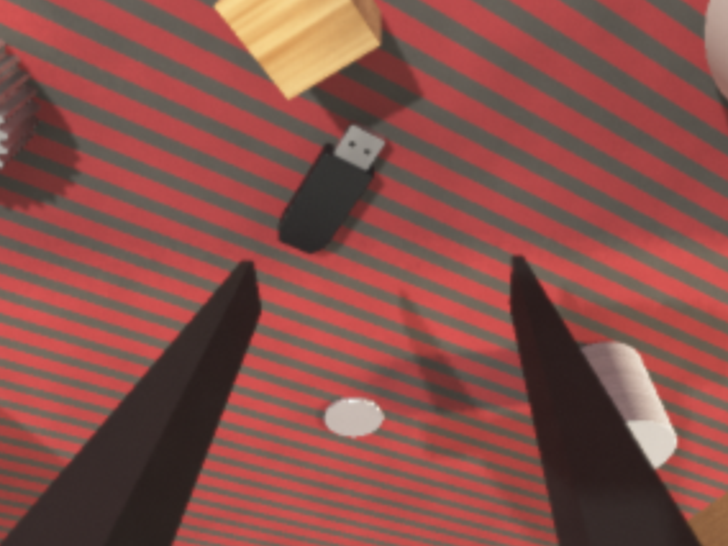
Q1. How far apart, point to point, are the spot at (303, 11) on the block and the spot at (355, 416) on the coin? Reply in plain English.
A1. Straight line: 19 cm.

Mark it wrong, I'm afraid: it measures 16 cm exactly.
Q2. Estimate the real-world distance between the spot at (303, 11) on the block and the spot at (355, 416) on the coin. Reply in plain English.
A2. 16 cm, as you mentioned.

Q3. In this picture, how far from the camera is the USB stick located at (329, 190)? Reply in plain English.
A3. It's 16.4 cm away.

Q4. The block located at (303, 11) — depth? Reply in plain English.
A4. The depth is 11.6 cm.

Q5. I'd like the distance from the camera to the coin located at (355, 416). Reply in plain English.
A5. Depth: 23.7 cm.

